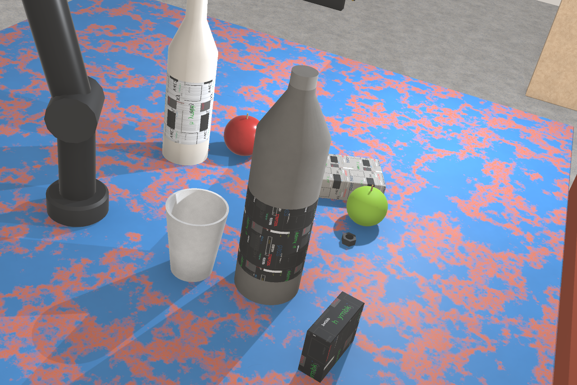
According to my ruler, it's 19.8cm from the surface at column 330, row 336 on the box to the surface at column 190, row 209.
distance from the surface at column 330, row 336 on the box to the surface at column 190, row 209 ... 19.8cm
